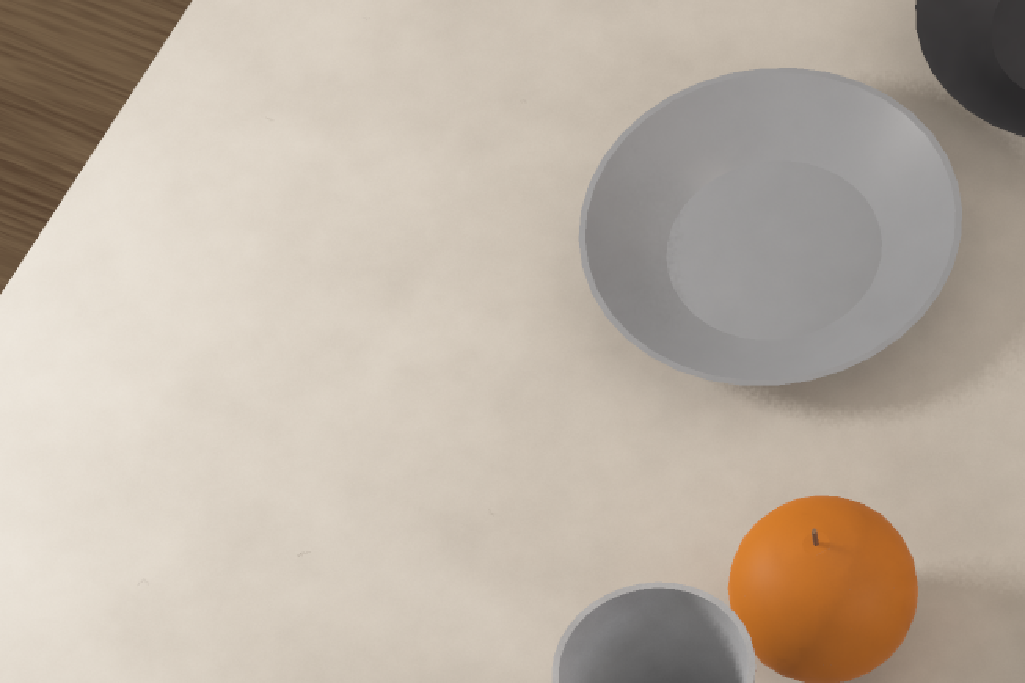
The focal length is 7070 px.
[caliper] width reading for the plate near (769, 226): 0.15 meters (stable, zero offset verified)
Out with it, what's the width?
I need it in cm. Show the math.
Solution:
True span = 15.0 cm (from the question)
Answer: 15.0 cm
